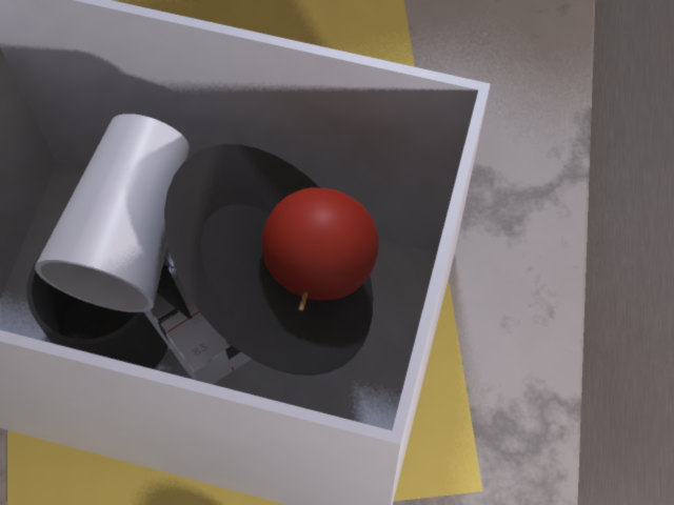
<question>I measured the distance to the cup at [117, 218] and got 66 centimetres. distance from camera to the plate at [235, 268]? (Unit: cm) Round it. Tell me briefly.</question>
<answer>69 centimetres from the camera.</answer>
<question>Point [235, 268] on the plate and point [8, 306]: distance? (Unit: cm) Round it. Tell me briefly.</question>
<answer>Straight line: 25 centimetres.</answer>
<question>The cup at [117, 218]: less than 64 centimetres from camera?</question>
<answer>no</answer>
